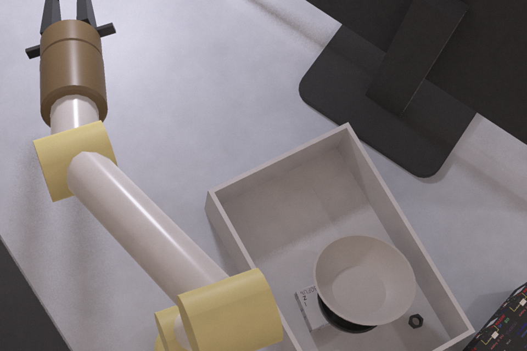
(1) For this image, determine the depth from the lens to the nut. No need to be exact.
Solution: 50 inches
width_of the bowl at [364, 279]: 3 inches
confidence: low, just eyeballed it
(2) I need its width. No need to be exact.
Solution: 5 inches
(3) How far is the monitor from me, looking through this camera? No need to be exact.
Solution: 47 inches
